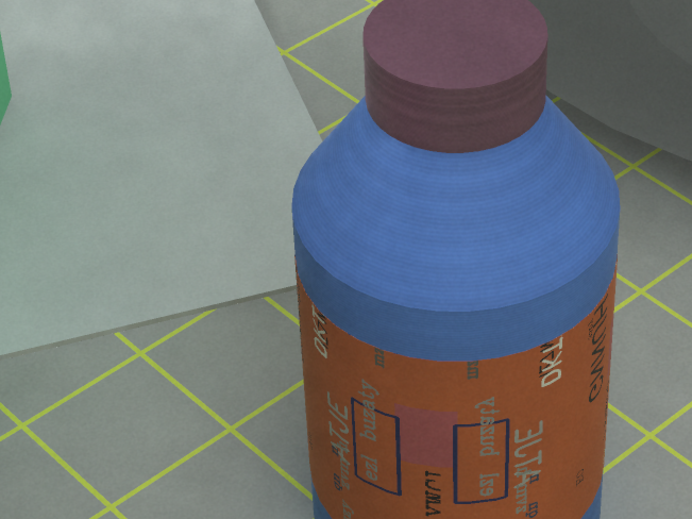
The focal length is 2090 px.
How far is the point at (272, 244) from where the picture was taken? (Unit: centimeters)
around 47.3 centimetres
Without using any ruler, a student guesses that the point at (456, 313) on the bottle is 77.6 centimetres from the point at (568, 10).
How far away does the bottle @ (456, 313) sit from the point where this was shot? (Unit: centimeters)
around 34.1 centimetres
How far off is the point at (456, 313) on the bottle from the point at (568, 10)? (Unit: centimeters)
around 19.6 centimetres
